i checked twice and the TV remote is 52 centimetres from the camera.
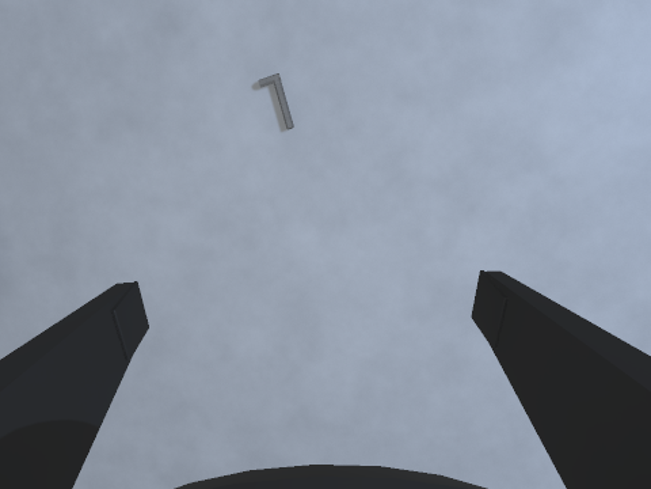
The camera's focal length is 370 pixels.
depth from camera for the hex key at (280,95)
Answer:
About 34.8 centimetres.
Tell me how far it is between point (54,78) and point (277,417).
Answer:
About 41.6 centimetres.
